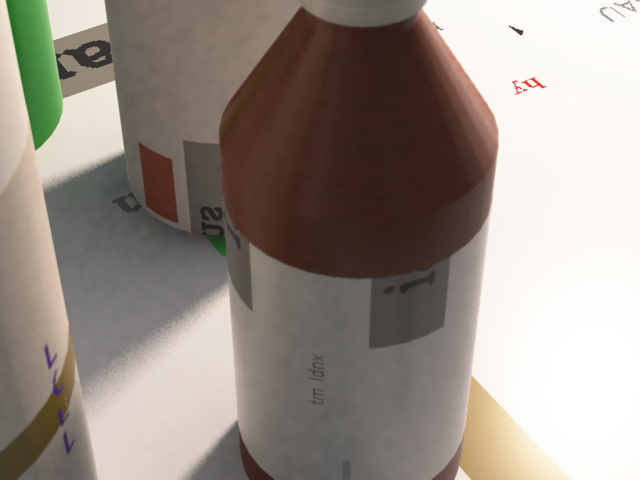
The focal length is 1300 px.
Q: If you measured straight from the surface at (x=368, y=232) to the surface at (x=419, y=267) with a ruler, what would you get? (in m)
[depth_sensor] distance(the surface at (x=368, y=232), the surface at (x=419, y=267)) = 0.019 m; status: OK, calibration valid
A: The stated value is 0.019 m.
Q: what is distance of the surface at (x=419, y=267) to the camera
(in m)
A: The depth is 0.306 m.
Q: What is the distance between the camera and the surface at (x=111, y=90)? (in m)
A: It's 0.531 m away.
